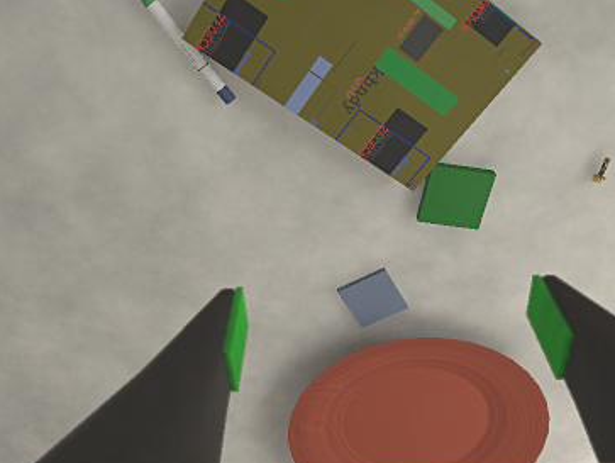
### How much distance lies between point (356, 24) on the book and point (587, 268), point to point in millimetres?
The straight-line distance between point (356, 24) on the book and point (587, 268) is 295mm.

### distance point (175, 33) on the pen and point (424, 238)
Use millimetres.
Measured point to point, point (175, 33) on the pen and point (424, 238) are 254mm apart.

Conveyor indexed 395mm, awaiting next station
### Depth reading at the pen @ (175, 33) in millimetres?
The depth of the pen @ (175, 33) is 363mm.

